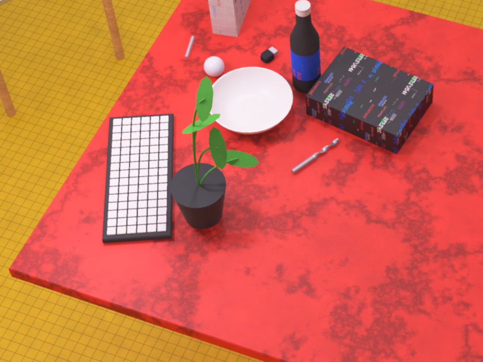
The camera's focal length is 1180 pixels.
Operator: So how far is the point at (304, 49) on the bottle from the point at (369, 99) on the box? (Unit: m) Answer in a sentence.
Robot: My estimate is 0.16 metres.
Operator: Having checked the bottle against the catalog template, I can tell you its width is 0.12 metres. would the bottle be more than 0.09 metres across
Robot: Yes
